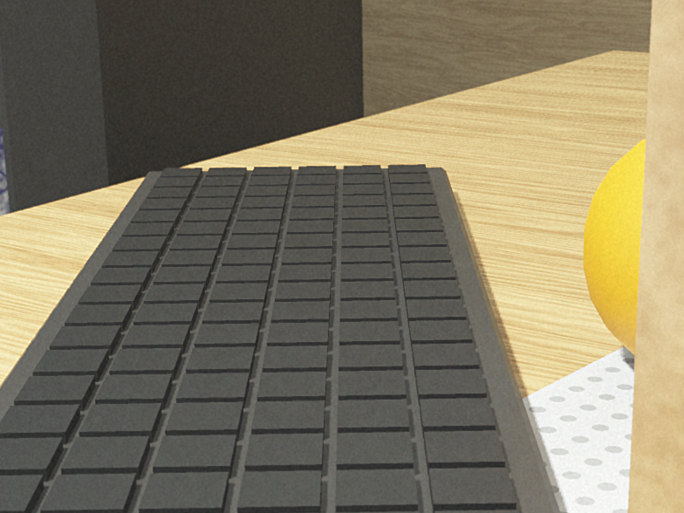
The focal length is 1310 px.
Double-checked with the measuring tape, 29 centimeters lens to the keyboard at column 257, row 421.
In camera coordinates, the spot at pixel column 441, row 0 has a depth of 396.6 centimeters.
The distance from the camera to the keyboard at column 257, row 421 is 29 centimeters.
